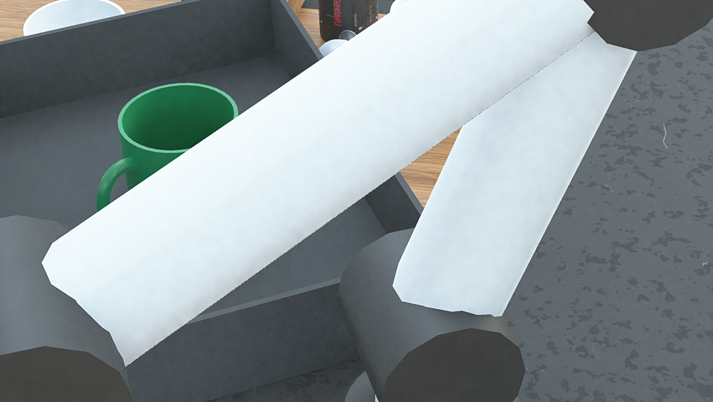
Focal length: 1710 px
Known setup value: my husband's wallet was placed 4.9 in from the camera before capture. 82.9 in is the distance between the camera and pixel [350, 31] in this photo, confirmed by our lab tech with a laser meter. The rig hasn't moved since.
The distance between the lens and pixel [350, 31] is 82.9 in.
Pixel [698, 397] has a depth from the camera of 64.7 in.
